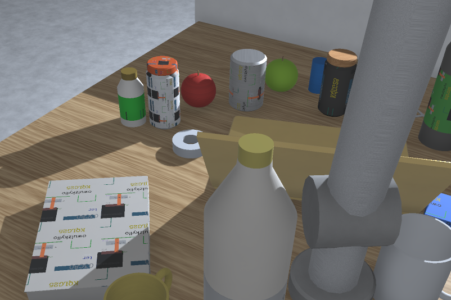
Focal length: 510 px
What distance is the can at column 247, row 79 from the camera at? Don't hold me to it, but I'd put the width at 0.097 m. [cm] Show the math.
Real span ~ 7.1 cm
Edge pixels: (229, 79), (264, 80)
Apparent span = sqrt((264 - 229)**2 + (80 - 79)**2) = 35 px
Distance = focal length * real span / apparent span = 510 * 7.1 / 35 = 103.5 cm
